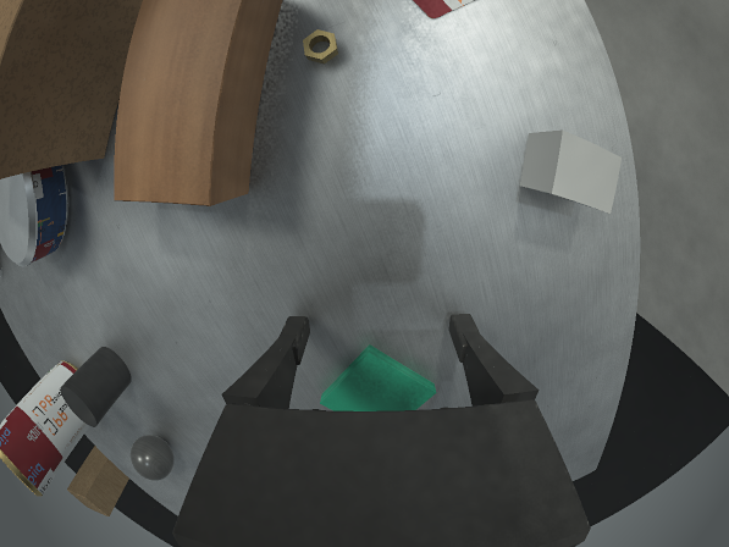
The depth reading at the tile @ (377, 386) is 15 cm.
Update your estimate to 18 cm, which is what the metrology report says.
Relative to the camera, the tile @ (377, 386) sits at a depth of 18 cm.
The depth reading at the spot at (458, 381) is 19 cm.
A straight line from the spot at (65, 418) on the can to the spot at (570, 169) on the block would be 44 cm long.
